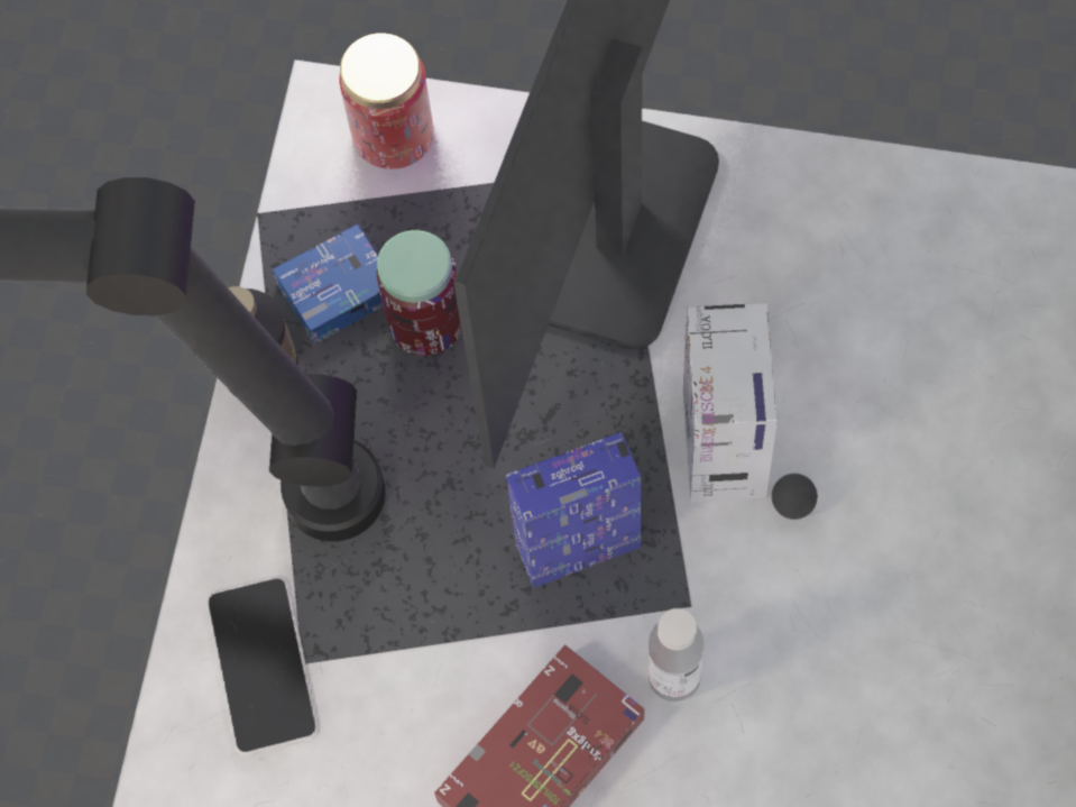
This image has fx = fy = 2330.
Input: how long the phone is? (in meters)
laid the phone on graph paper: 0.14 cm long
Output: It looks closer to 0.14 m, so I'd double-check that 0.14 cm.
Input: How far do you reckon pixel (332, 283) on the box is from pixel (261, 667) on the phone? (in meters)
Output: 0.35 m
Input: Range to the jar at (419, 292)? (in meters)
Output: 1.94 m
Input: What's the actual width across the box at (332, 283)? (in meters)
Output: 0.08 m
